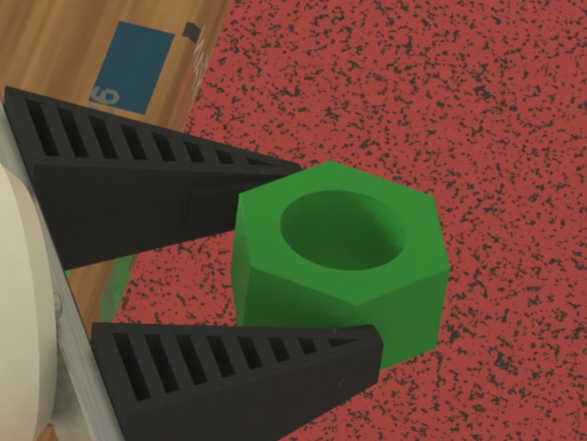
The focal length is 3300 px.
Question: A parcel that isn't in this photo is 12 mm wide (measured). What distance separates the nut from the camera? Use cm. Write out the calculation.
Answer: True span ≈ 4.2 cm
Edge pixels: (235, 228), (445, 292)
Span in the image = √((445 - 235)² + (292 - 228)²) = 220 px
Distance = focal length · true span / span in the image = 3300 · 4.2 / 220 = 63.0 cm
